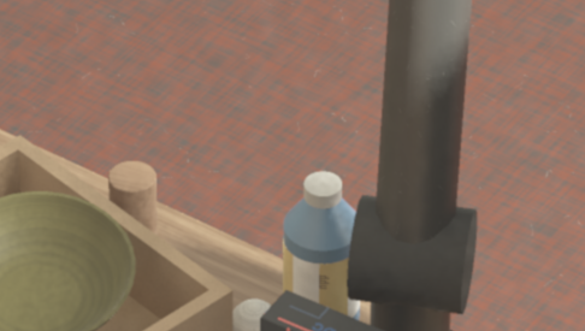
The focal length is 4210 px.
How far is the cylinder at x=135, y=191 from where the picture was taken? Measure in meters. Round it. I'd say 3.4 m.
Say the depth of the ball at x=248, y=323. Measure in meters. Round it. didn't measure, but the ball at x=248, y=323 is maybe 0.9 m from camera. Approximately 3.4 m.
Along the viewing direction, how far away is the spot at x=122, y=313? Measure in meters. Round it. I'd estimate 3.4 m.
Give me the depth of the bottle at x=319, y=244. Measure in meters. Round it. Roughly 3.3 m.
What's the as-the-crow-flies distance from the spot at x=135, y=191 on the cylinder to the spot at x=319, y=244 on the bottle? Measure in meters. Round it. The distance is about 0.2 m.
